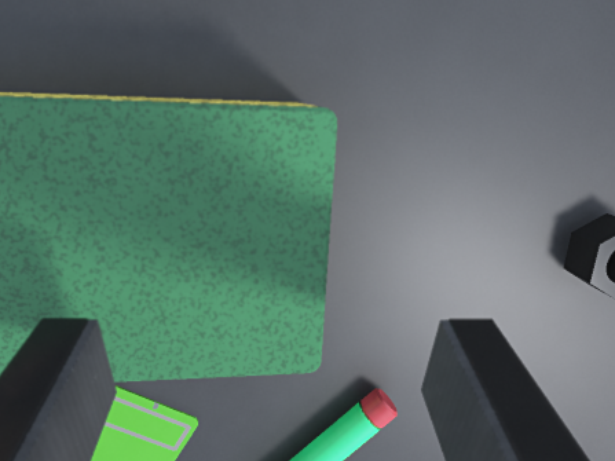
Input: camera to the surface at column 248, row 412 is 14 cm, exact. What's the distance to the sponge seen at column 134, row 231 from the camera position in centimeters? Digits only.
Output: 8.3
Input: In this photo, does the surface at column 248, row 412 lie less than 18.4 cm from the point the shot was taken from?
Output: Yes.
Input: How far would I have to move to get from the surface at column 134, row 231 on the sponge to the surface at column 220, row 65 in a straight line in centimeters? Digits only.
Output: 4.9
